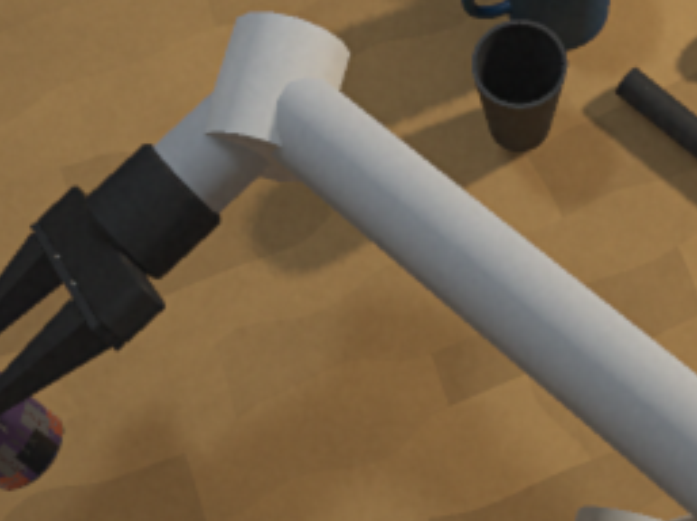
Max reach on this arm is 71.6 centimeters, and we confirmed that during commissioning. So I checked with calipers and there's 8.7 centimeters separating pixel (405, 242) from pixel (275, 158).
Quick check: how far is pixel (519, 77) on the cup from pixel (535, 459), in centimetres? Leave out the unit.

20.3

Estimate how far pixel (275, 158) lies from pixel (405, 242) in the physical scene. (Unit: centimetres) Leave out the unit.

8.7

